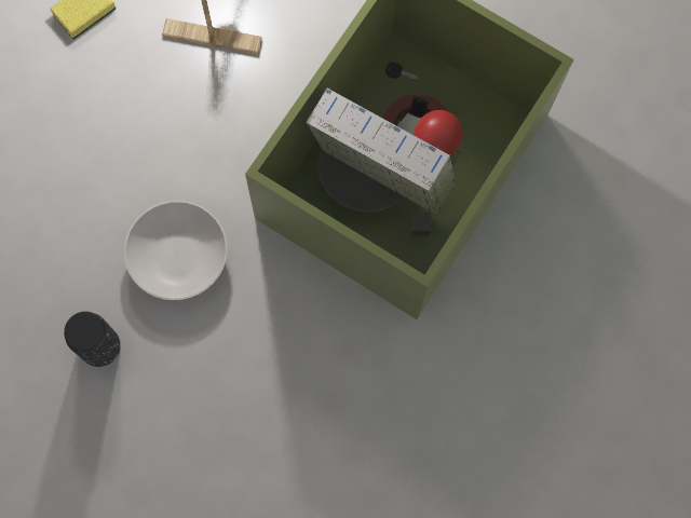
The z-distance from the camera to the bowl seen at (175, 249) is 189 cm.
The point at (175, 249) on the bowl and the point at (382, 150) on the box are 39 cm apart.
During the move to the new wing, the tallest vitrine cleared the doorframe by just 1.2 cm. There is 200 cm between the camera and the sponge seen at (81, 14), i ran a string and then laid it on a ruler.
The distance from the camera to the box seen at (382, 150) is 174 cm.
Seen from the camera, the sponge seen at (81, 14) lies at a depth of 200 cm.
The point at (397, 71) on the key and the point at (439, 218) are 26 cm apart.
